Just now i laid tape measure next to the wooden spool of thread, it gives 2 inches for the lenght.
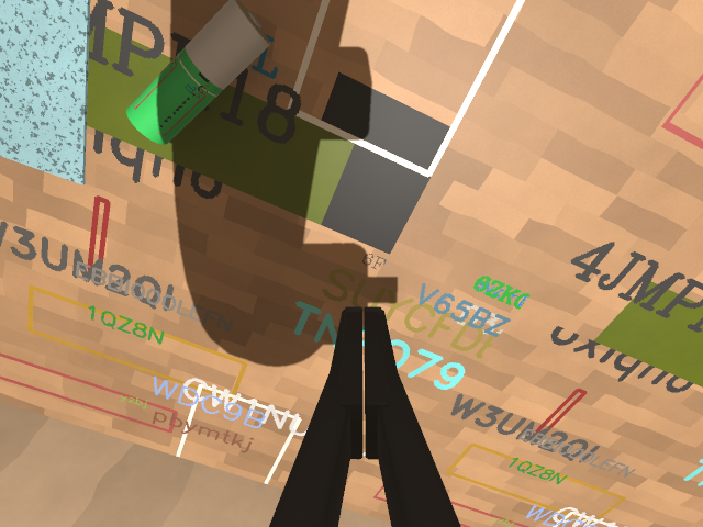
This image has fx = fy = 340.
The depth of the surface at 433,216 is 7.3 inches.
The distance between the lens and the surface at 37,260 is 8.2 inches.
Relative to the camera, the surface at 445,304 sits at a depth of 8.3 inches.
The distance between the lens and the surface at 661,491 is 10.8 inches.
